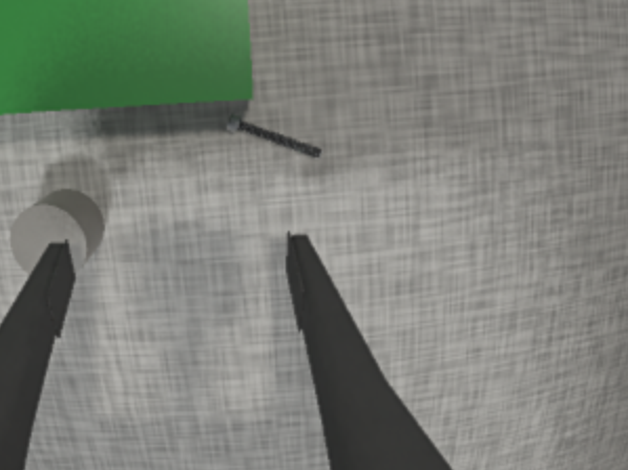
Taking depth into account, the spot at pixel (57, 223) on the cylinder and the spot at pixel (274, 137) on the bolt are 0.07 m apart.
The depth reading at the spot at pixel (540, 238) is 0.21 m.
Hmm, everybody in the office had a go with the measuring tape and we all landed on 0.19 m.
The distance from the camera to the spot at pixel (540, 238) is 0.19 m.
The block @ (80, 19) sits 0.12 m from the camera.
